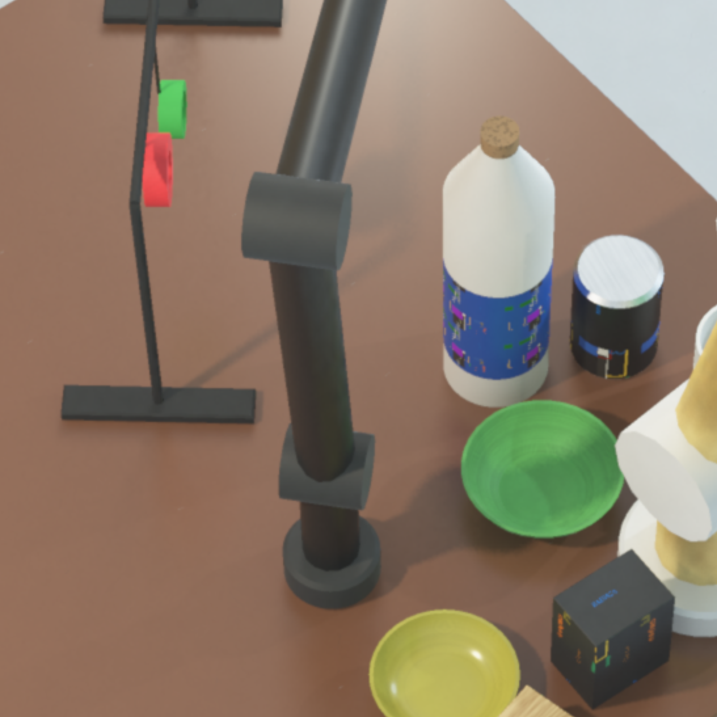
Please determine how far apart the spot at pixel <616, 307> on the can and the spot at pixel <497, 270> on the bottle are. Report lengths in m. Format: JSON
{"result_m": 0.13}
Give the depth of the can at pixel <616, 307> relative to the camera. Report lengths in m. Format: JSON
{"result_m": 2.89}
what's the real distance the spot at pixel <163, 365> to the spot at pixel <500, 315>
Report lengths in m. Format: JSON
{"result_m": 0.31}
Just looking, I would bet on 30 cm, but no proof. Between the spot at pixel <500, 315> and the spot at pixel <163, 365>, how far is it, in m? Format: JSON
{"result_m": 0.31}
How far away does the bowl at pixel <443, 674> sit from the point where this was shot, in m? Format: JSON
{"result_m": 2.82}
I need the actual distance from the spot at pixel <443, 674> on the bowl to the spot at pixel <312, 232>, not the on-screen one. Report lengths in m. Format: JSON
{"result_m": 0.55}
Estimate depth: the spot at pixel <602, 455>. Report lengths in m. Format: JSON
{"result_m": 2.92}
